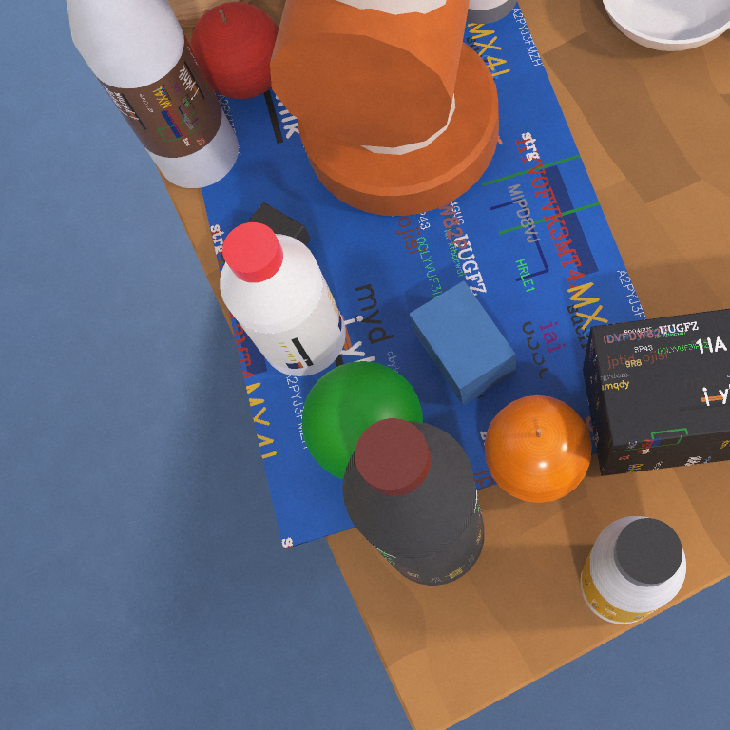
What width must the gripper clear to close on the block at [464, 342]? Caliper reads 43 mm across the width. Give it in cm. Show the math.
Actual span = 4.3 cm (your figure)
So the width is 4.3 cm.
